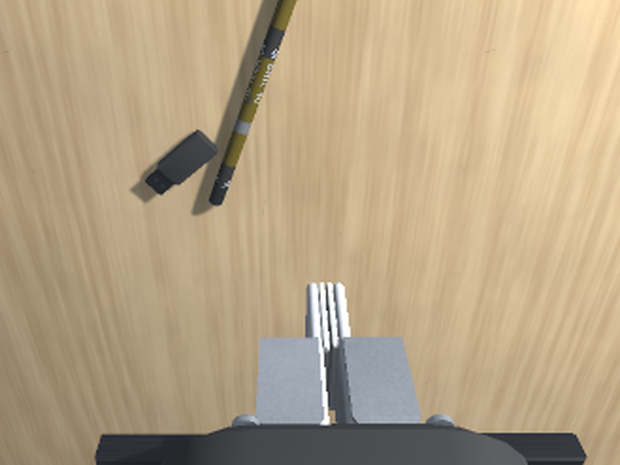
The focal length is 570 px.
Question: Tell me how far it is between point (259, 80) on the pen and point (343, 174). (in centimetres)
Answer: Approximately 7.3 cm

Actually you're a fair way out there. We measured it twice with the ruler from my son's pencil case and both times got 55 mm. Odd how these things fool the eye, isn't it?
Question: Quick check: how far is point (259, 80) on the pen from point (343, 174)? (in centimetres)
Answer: 5.5 cm

